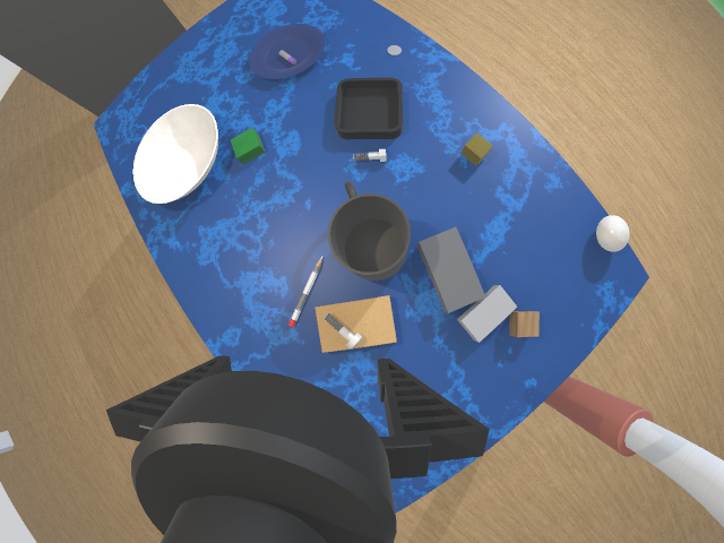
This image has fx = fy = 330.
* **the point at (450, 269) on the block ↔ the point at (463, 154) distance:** 0.185 metres.
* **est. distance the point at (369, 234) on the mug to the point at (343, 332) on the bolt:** 0.142 metres.
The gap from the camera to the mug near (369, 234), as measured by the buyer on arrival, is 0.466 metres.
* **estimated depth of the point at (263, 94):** 0.51 metres.
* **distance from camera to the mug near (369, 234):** 0.466 metres.
